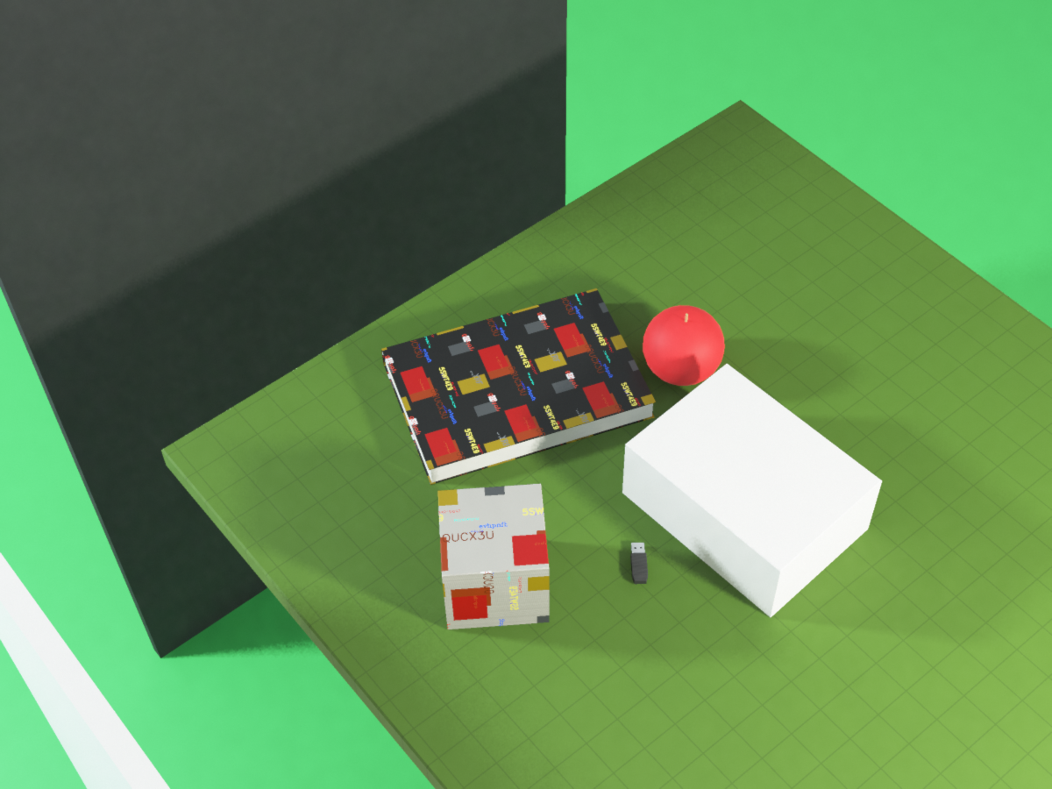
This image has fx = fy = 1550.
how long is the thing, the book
0.8 ft.

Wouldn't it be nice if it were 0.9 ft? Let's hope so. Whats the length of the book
0.8 ft.

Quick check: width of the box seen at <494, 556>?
0.3 ft.

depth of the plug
4.7 ft.

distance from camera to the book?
5 ft.

